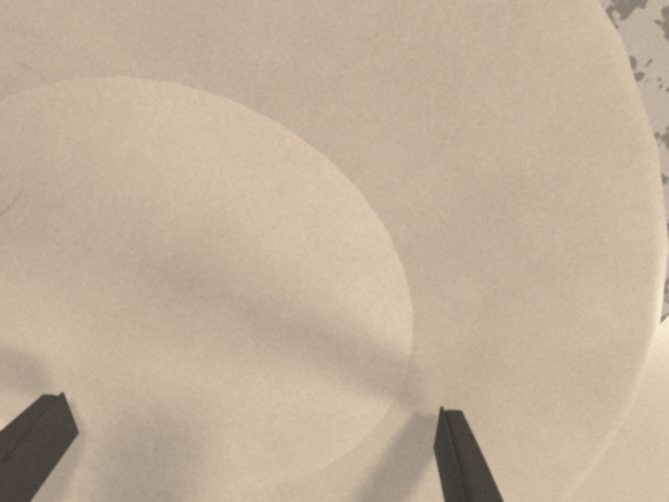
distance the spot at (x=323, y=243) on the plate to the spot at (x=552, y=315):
56 mm.
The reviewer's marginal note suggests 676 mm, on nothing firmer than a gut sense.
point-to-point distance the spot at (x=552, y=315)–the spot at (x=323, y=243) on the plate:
56 mm.
